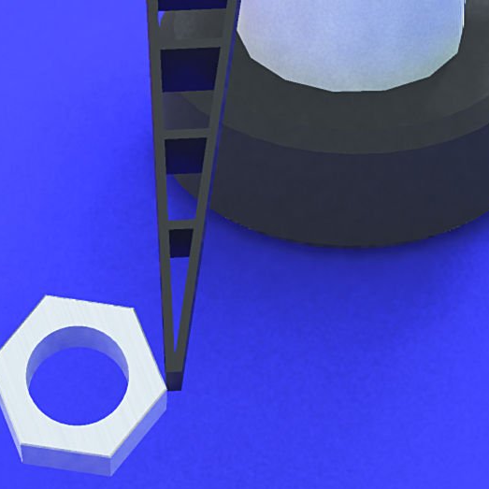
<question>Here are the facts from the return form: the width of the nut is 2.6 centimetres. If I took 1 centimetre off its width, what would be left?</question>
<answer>1.6 centimetres.</answer>
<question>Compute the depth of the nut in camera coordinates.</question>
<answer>66.1 centimetres.</answer>
